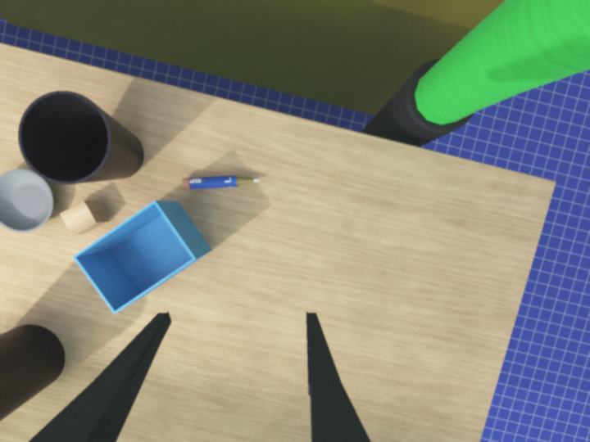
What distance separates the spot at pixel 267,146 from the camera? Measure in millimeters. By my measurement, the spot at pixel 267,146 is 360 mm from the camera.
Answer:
360 mm
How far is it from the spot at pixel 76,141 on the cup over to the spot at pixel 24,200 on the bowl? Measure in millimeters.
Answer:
117 mm
